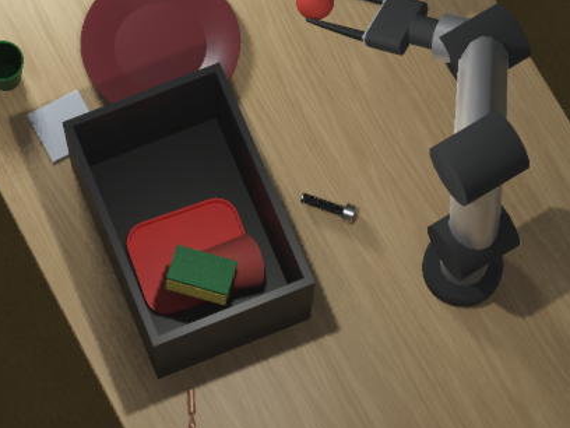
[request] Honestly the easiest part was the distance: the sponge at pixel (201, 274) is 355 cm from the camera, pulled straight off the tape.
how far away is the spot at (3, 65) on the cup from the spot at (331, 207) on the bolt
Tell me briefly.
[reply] Straight line: 59 cm.
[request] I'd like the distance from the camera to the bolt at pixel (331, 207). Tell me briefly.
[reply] 373 cm.
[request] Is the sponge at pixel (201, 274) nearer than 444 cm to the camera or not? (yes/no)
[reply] yes
